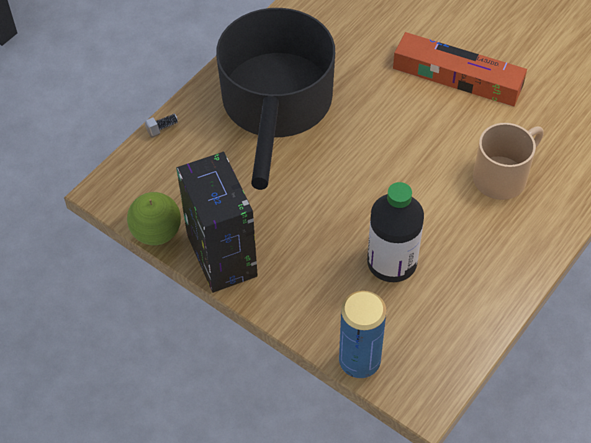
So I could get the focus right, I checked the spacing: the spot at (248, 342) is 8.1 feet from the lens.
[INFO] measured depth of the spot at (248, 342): 8.1 feet
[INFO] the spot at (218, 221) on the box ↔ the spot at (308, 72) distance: 1.4 feet
